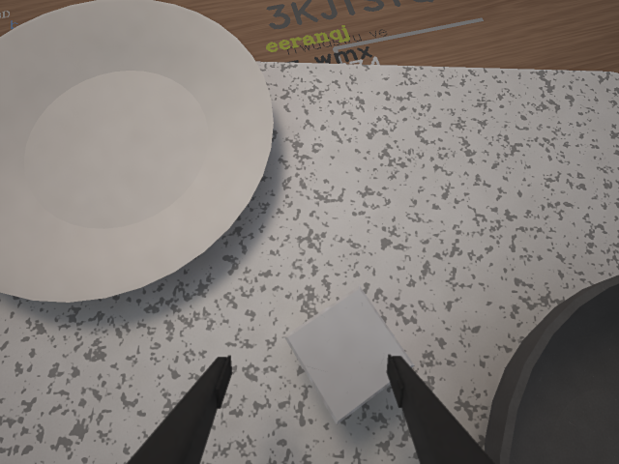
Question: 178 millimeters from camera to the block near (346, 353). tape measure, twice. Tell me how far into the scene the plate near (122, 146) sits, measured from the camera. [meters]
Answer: around 0.269 m

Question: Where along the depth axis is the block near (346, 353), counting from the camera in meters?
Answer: 0.178 m

